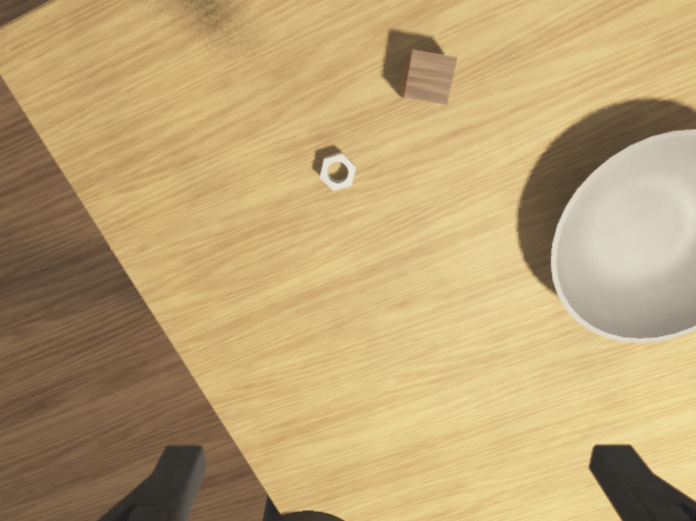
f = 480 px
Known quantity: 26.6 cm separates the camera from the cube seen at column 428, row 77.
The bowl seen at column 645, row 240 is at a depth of 32.1 cm.
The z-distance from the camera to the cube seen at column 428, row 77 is 26.6 cm.
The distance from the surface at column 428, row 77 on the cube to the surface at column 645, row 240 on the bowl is 18.7 cm.
